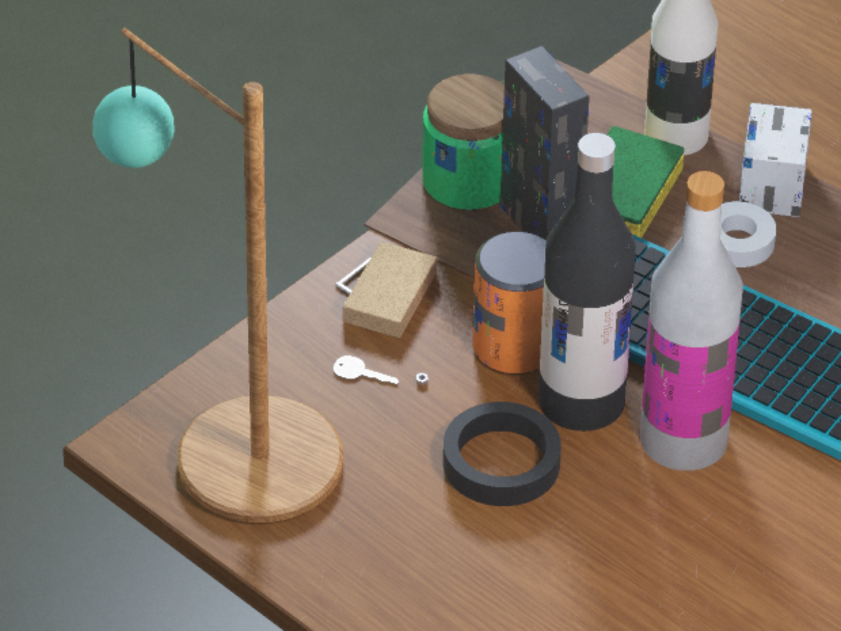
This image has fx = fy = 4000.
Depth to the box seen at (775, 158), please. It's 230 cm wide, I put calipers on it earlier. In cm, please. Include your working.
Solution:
230 cm can't be right, so I'll go by the picture.
Actual span: about 5.5 cm
Opposite edges: (743, 156), (804, 163)
Span in pixels = sqrt((804 - 743)^2 + (163 - 156)^2) = 61 px
Distance = focal length * actual span / span in pixels = 4000 * 5.5 / 61 = 360.7 cm
